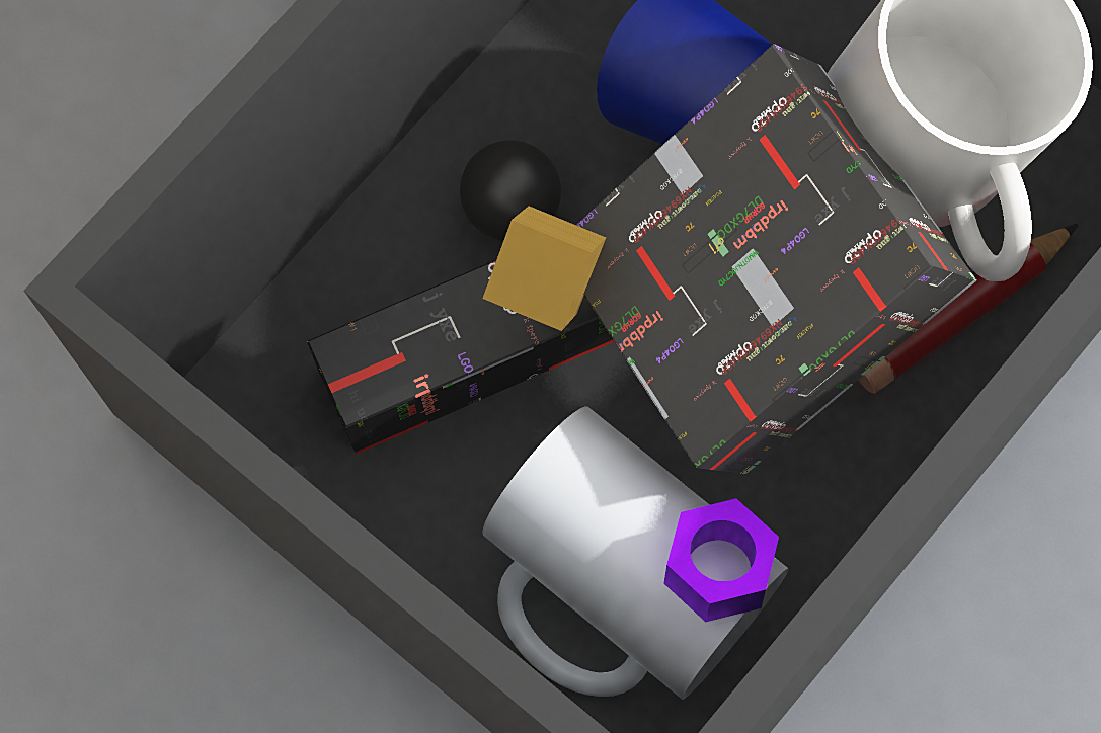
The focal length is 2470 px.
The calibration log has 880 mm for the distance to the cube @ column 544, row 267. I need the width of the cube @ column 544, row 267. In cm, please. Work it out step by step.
Depth ~ 88.0 cm (as stated)
Edge pixels: (500, 250), (586, 285)
Size in pixels = sqrt((586 - 500)**2 + (285 - 250)**2) = 93 px
Physical size = depth * size in pixels / focal length = 88.0 * 93 / 2470 = 3.3 cm
